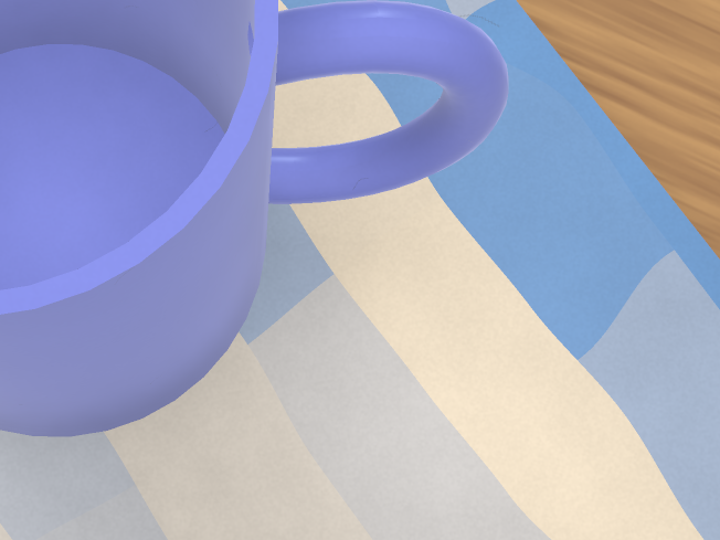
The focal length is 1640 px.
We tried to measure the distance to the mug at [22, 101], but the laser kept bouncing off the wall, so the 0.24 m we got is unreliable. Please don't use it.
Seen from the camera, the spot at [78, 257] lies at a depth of 0.306 m.
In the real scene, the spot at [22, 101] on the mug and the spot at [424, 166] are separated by 0.085 m, point to point.
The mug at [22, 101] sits 0.312 m from the camera.
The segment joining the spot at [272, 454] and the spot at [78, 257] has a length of 0.052 m.
